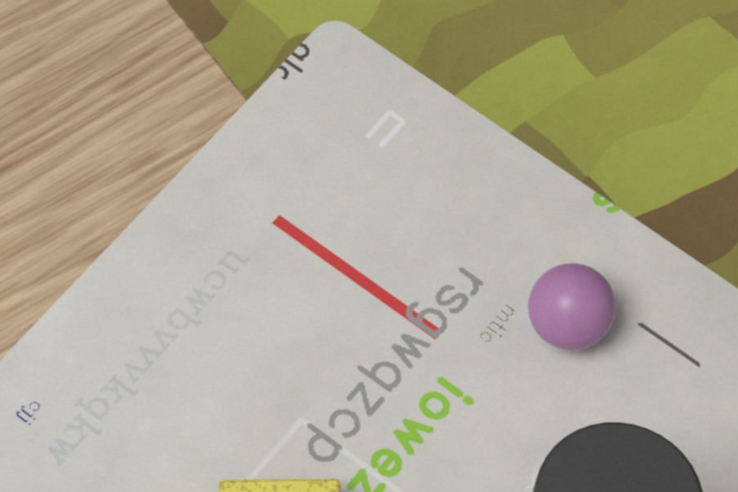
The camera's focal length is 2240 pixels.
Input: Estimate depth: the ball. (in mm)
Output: 1075mm
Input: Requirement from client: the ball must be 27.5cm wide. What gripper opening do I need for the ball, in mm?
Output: 42mm
